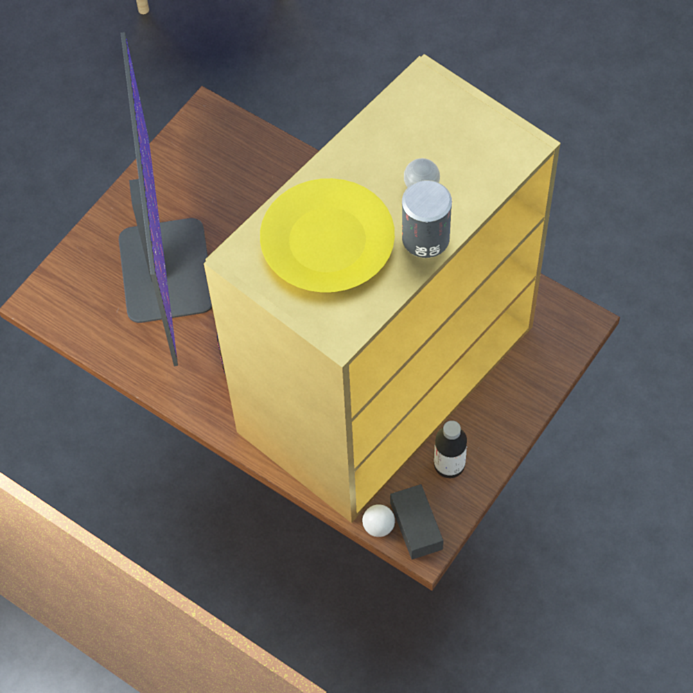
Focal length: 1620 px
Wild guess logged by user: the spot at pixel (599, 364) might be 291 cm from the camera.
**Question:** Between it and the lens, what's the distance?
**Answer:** 375 cm

